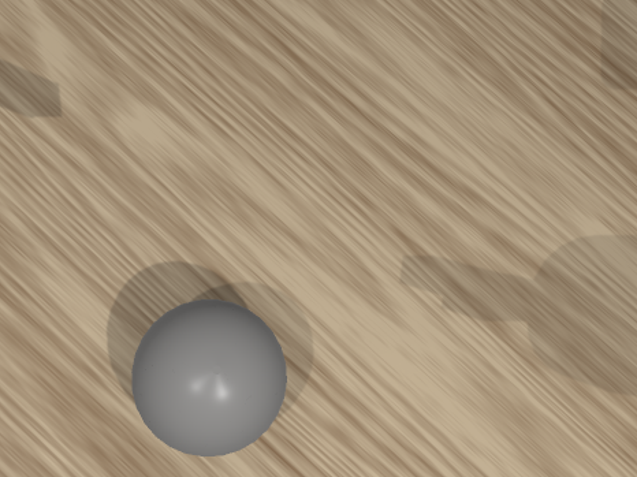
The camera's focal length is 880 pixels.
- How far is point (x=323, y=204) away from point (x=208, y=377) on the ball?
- 12.9 centimetres
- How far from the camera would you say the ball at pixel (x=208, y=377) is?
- 34.7 centimetres
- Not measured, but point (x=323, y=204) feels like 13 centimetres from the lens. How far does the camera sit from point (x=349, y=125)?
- 45.7 centimetres
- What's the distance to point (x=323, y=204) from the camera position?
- 44.4 centimetres
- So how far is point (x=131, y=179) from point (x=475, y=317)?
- 18.4 centimetres
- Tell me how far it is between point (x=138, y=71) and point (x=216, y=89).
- 4 centimetres
